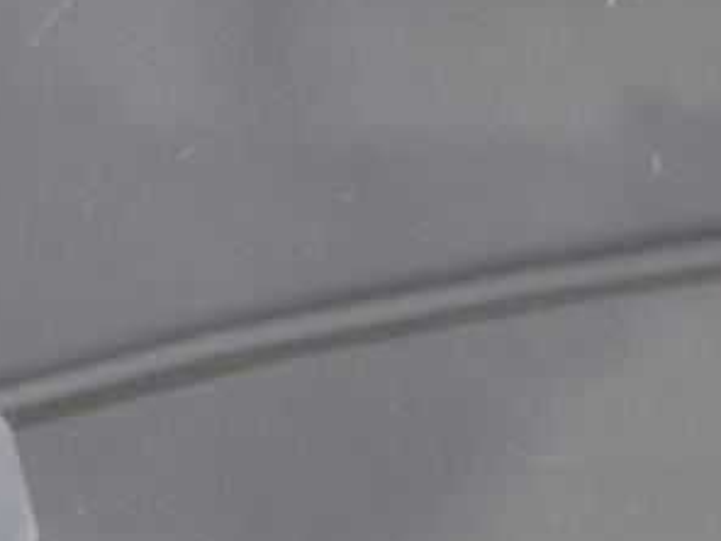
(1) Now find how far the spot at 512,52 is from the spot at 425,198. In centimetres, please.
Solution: 2.8
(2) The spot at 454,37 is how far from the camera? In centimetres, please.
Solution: 20.4
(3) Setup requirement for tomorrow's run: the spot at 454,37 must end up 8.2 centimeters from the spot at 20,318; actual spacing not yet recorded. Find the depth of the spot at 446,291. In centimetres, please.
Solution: 22.3
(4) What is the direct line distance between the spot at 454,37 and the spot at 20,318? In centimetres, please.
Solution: 9
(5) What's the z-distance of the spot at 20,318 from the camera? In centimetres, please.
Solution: 24.6
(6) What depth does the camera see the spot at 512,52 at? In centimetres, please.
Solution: 20.3
